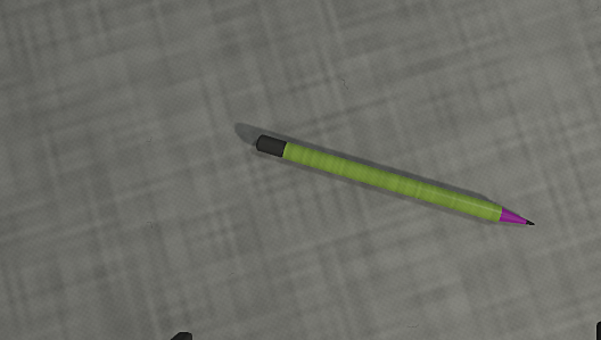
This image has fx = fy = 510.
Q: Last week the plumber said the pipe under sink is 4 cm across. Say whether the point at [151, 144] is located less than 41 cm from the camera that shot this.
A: yes
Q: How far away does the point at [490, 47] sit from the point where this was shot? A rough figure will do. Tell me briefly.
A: The range from the camera to the point at [490, 47] is 23 cm.
